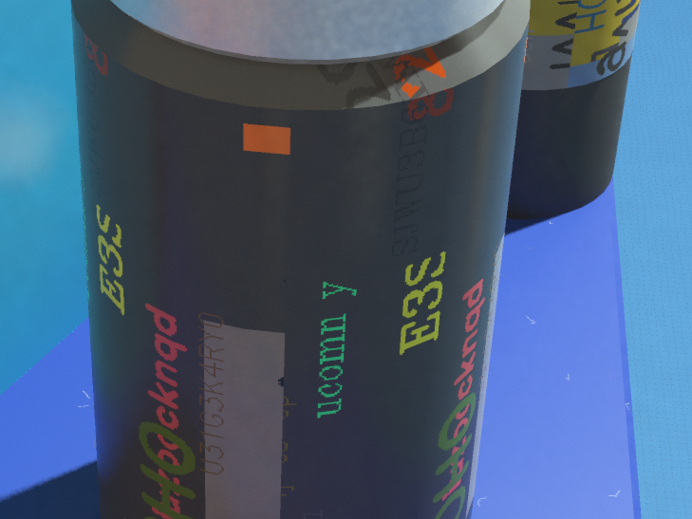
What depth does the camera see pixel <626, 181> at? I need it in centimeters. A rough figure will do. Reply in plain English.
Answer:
Estimated at 190 cm.
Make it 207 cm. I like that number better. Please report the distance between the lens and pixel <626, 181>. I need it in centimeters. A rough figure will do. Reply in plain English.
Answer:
It's roughly 190 cm from the lens.
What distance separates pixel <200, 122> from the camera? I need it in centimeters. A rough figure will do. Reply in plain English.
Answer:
Roughly 27 cm.
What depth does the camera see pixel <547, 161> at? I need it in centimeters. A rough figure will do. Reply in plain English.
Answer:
The depth is 45 cm.
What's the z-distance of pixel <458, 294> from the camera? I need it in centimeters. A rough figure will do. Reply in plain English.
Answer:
Looks like 30 cm.
